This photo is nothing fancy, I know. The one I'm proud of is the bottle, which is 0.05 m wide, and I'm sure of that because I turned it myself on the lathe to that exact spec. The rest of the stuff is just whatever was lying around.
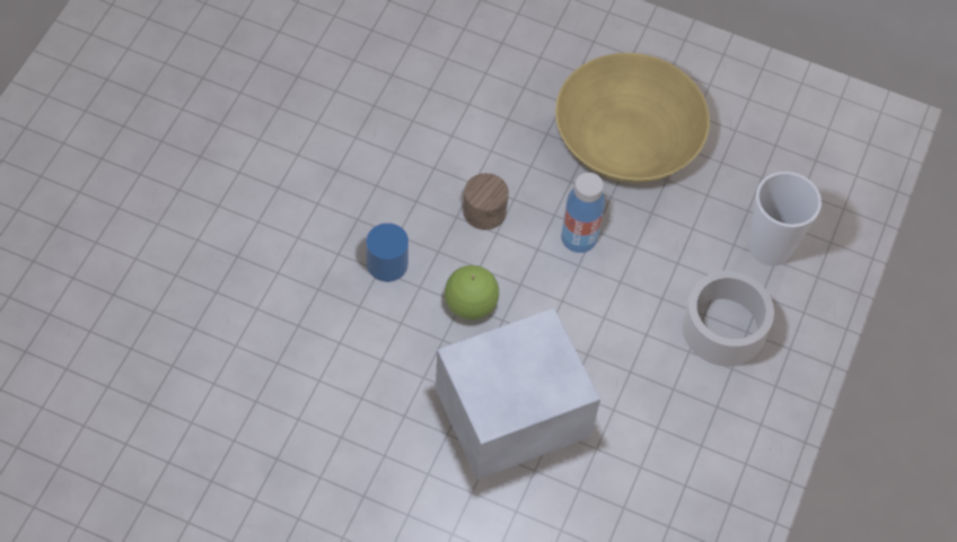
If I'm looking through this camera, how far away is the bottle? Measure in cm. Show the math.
Actual size = 5.0 cm, as given
Endpoints: (566, 209), (601, 216)
Size in the image = sqrt((601 - 566)^2 + (216 - 209)^2) = 36 px
Focal length ≈ 1700 px
Distance from the camera = focal length * actual size / size in the image = 1700 * 5.0 / 36 = 236.1 cm
